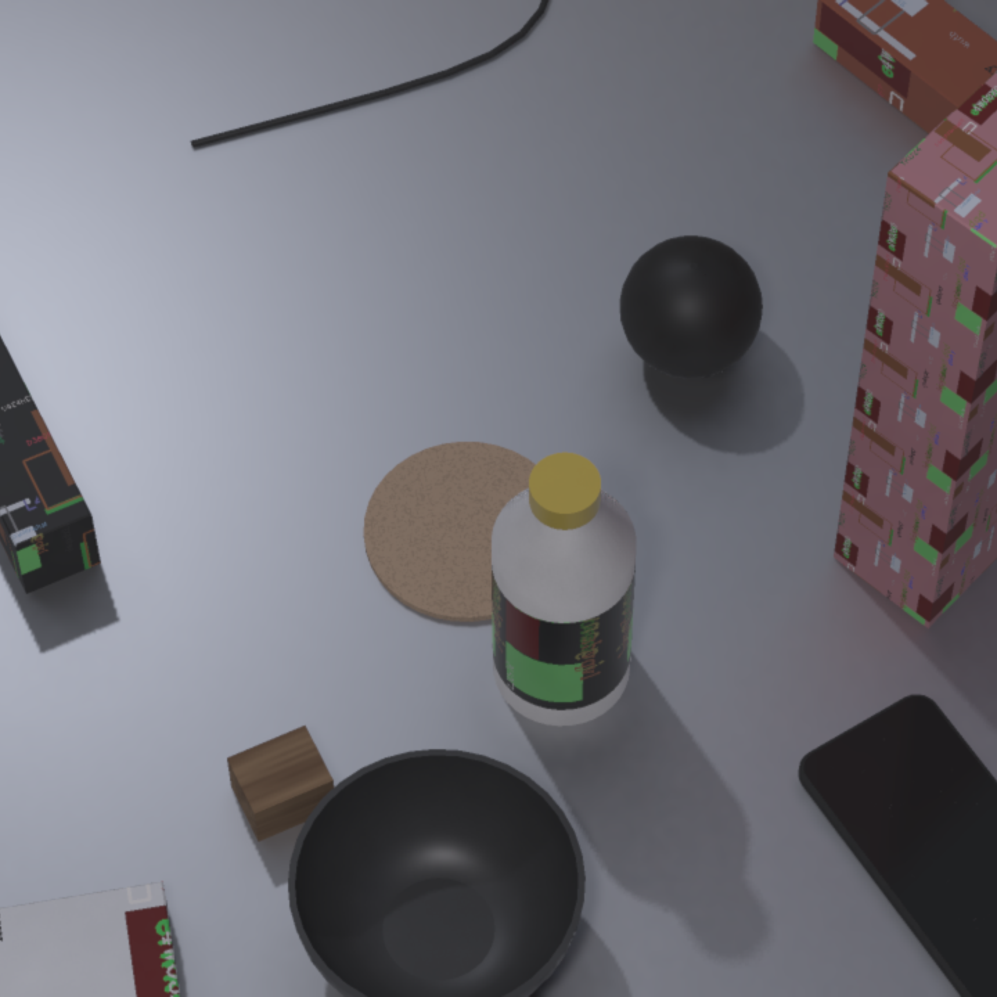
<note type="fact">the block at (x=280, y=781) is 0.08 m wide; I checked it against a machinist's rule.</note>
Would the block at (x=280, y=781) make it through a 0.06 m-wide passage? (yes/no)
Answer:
no
